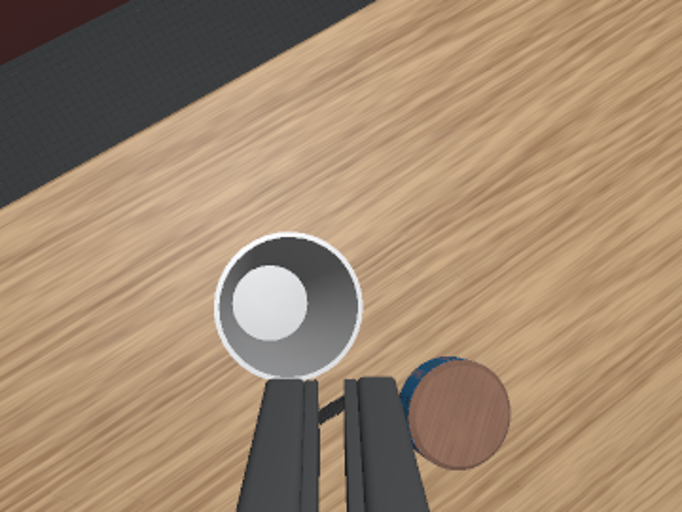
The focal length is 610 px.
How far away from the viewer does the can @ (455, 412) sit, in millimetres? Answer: 467mm
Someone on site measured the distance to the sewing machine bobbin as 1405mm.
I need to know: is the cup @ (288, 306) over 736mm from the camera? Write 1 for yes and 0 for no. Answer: 0
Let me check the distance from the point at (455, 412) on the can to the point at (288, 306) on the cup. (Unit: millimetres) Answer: 151mm
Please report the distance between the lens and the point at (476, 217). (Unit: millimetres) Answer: 518mm
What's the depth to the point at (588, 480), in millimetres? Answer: 529mm
